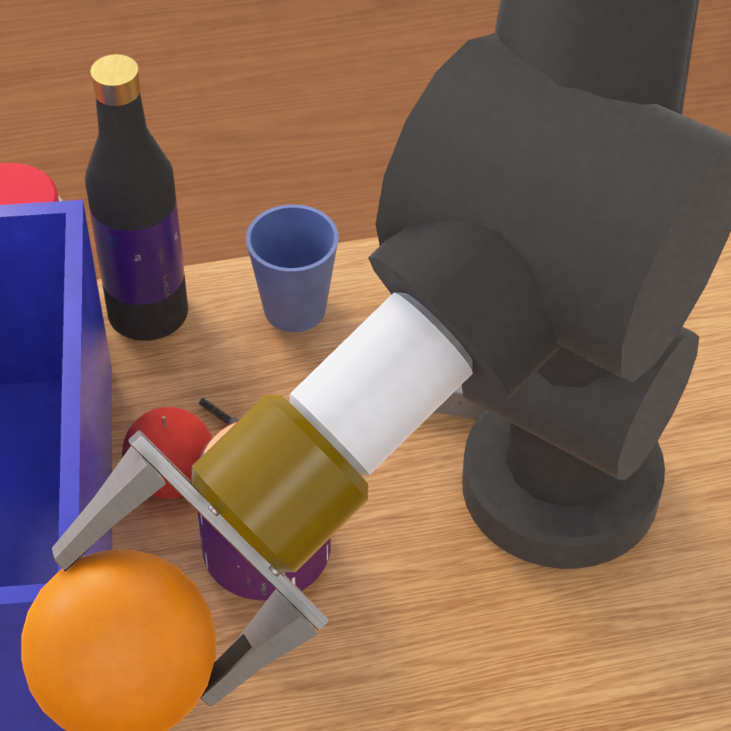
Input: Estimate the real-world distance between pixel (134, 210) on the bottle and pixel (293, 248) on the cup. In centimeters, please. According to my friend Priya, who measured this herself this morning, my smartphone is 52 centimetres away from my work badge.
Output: 15.1 centimetres.
